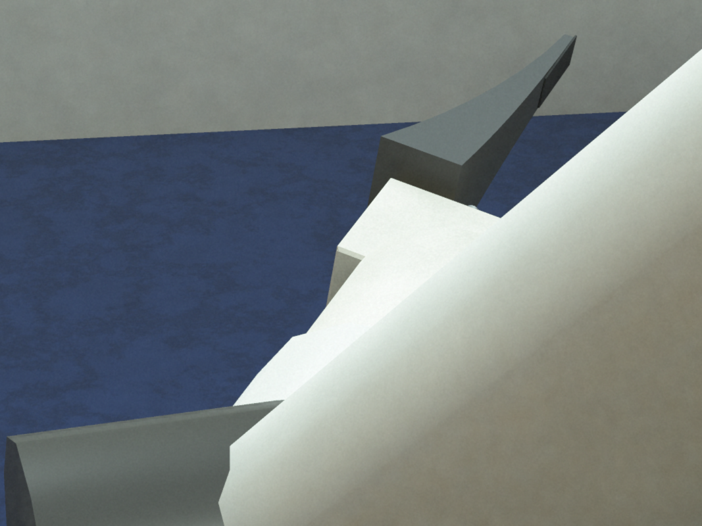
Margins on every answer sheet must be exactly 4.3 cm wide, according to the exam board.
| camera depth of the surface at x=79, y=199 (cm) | 309.9 |
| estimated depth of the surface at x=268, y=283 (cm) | 283.2 |
